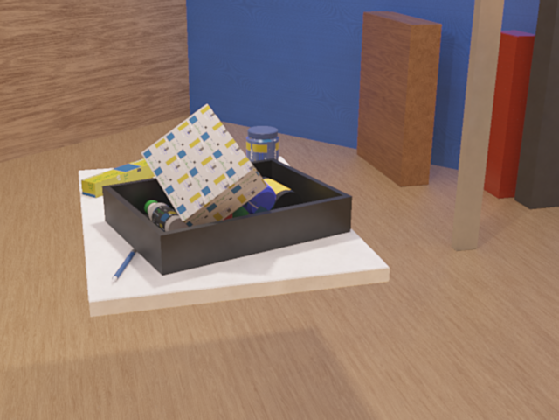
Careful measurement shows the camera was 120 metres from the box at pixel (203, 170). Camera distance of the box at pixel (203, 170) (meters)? Roughly 1.35 metres. The 120 metres figure must have the wrong number or unit.
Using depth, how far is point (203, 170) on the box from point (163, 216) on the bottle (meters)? ~0.14 metres
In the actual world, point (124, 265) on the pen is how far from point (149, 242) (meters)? ~0.06 metres
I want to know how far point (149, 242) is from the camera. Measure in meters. ~1.3 metres
